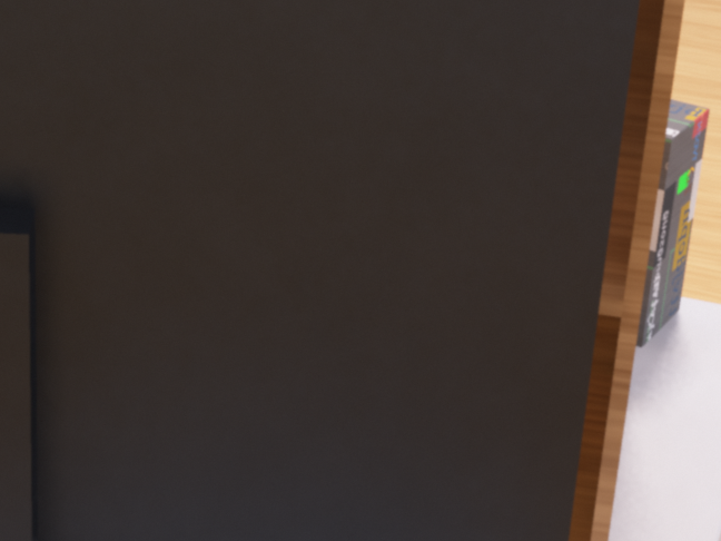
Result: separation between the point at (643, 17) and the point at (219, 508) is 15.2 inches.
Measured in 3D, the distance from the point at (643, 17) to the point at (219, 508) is 15.2 inches.
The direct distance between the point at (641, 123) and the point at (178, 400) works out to 12.7 inches.
